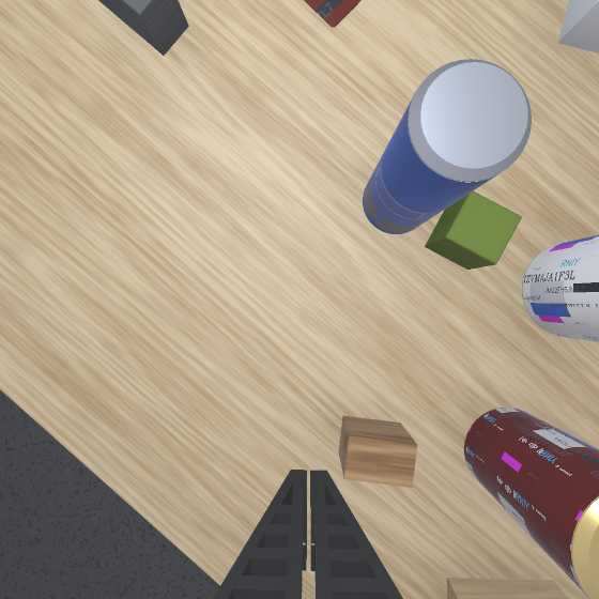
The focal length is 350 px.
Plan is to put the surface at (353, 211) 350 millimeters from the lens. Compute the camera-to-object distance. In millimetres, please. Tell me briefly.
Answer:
284 millimeters.
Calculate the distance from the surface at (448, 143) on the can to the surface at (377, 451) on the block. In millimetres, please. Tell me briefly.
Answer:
roughly 193 millimeters
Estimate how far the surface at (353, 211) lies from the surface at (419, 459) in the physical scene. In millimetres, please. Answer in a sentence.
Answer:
It comes to 206 millimeters.
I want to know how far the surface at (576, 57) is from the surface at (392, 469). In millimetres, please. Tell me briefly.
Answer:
~347 millimeters
